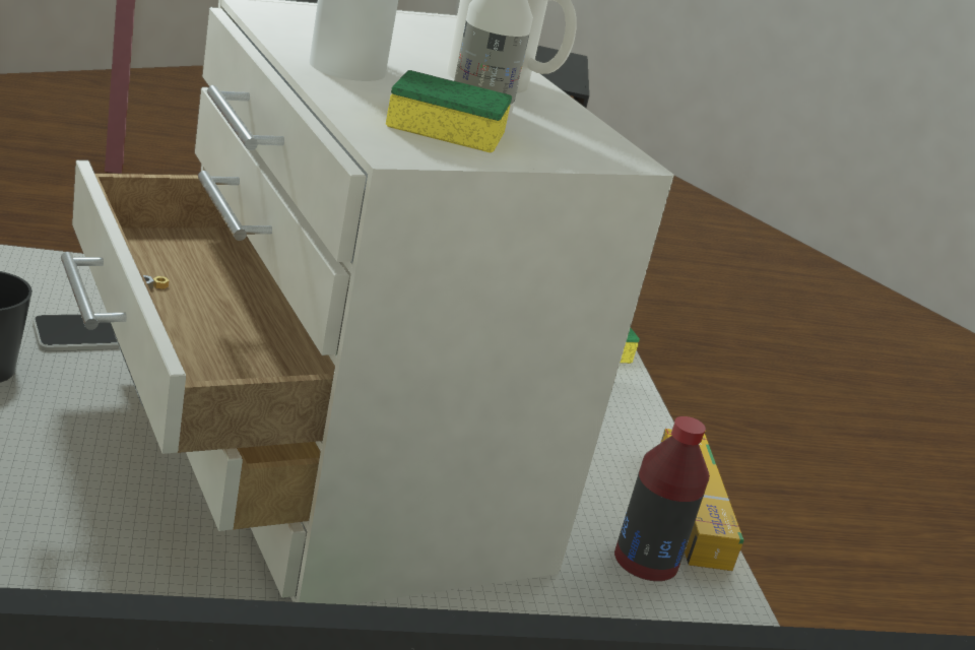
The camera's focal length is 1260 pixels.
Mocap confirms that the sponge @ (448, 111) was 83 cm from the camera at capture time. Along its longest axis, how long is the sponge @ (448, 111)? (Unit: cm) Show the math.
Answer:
Depth ≈ 83.0 cm (your figure)
Endpoints: (390, 96), (504, 125)
Span in the image = √((504 - 390)² + (125 - 96)²) = 118 px
Physical span = depth · span in the image / focal length = 83.0 · 118 / 1260 = 7.8 cm
